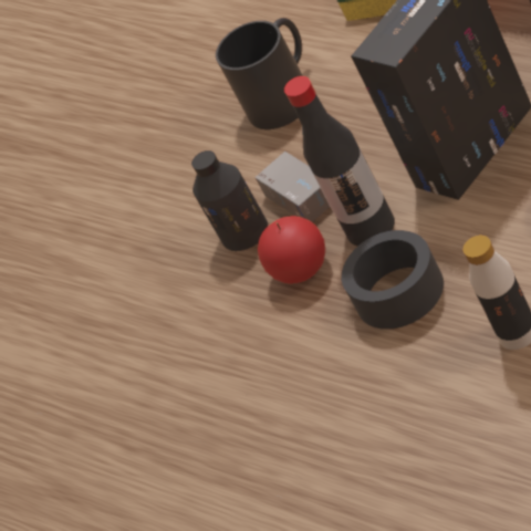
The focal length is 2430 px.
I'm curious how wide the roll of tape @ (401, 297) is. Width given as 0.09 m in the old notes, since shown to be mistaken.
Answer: 0.1 m wide.
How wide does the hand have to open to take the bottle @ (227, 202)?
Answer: Somewhere near 0.06 m.
